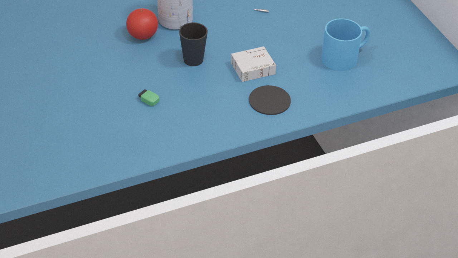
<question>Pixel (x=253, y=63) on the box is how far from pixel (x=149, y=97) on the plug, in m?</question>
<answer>~0.25 metres.</answer>
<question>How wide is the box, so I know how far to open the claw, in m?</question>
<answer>~0.09 metres.</answer>
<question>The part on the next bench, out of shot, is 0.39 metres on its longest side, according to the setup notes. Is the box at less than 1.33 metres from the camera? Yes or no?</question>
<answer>No.</answer>
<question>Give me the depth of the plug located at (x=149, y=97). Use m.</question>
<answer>~1.84 metres.</answer>
